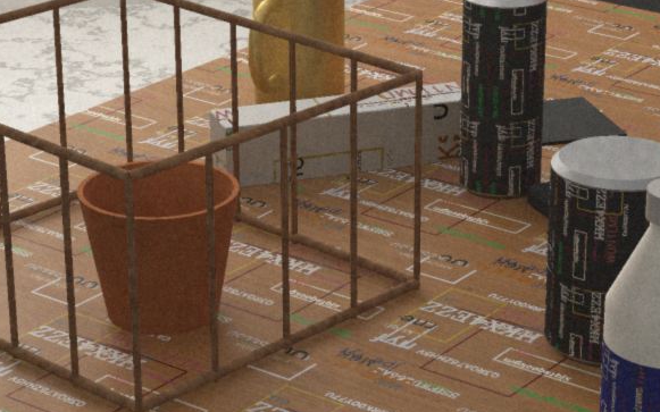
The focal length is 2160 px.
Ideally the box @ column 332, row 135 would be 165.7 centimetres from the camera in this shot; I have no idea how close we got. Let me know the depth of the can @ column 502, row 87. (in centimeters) Approximately 135.1 centimetres.
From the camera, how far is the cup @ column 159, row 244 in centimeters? Approximately 117 centimetres.
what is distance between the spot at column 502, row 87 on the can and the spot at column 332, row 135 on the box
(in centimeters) Approximately 12.6 centimetres.
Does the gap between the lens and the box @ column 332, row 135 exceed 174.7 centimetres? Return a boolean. False
